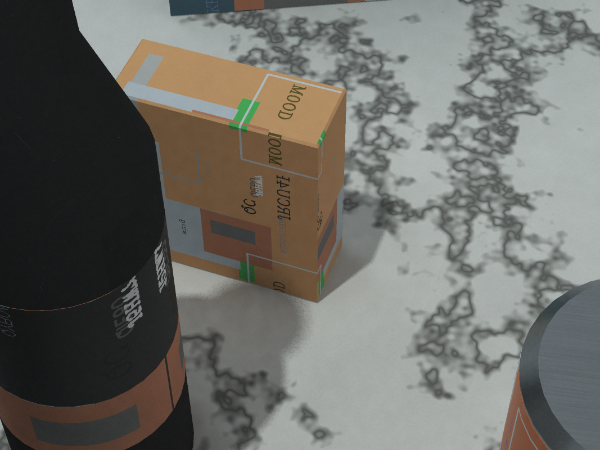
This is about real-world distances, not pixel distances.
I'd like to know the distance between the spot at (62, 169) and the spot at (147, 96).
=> 4.9 inches
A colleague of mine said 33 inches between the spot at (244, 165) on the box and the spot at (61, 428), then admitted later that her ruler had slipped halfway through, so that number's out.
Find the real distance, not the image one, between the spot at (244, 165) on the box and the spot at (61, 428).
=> 4.3 inches
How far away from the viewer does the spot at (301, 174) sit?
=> 16.6 inches
